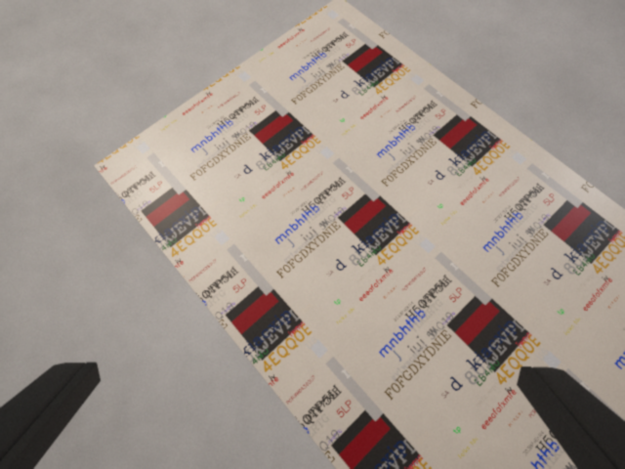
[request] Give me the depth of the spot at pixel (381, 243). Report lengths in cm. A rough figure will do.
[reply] 21 centimeters.
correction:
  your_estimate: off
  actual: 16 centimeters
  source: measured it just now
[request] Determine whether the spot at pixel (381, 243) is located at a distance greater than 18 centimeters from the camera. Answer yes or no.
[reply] No.
